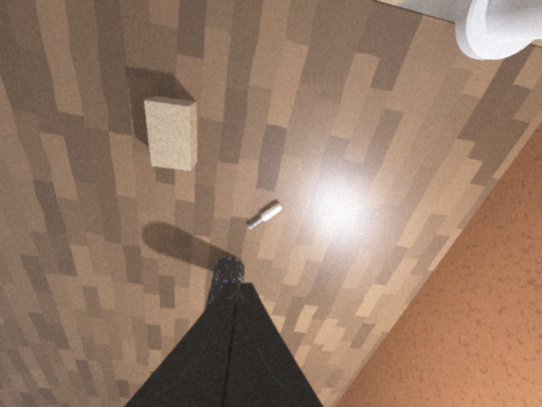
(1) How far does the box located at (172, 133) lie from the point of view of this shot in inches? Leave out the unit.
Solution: 11.3
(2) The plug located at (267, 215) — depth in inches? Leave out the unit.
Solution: 14.8
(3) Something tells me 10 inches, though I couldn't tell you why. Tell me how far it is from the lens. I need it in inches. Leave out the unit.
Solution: 14.8
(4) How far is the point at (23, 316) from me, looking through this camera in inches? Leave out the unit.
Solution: 19.7
